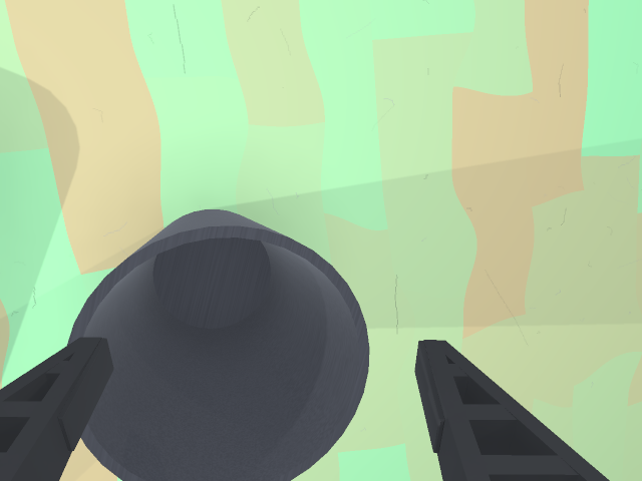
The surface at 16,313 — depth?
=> approximately 211 mm
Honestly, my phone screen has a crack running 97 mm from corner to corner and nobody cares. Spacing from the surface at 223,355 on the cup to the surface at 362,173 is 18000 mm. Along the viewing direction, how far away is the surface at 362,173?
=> approximately 233 mm
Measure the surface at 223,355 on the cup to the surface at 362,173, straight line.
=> 18000 mm can't be right. It looks like about 98 mm.
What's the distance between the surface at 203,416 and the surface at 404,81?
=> approximately 158 mm
